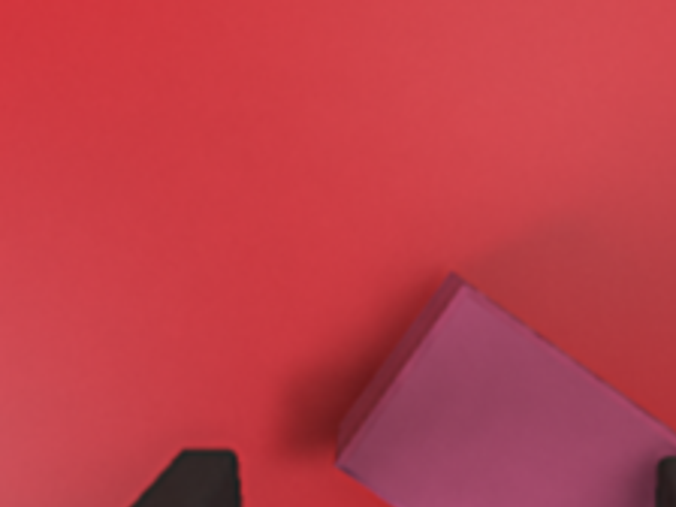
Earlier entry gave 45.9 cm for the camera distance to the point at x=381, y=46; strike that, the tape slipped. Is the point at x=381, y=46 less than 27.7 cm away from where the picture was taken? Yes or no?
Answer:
yes
